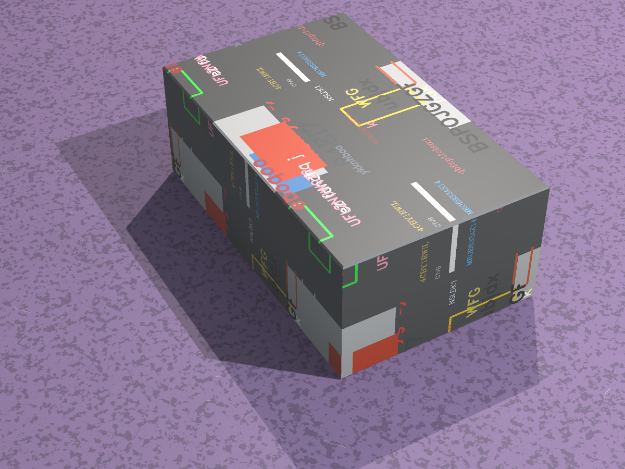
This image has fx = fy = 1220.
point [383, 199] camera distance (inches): 19.7
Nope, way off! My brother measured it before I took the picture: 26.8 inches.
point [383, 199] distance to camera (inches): 26.8
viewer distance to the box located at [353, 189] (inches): 27.1
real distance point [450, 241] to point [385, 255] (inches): 1.7
